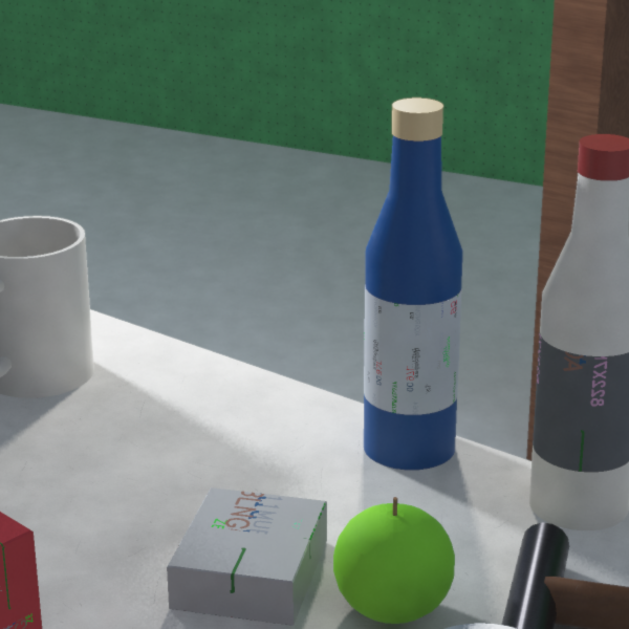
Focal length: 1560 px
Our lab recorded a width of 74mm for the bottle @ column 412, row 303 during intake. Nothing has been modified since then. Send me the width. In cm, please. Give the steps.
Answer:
Physical size = 7.4 cm (from the question)
So the width is 7.4 cm.
